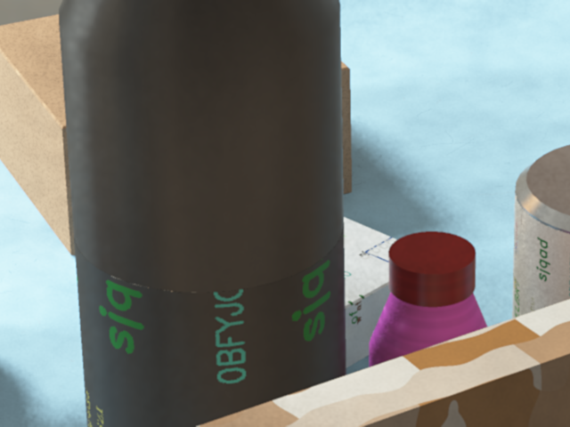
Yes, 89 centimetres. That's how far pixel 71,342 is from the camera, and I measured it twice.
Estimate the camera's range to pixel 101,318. 68.6 centimetres
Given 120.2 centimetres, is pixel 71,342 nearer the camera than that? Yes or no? Yes
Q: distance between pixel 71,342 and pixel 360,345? 9.9 centimetres
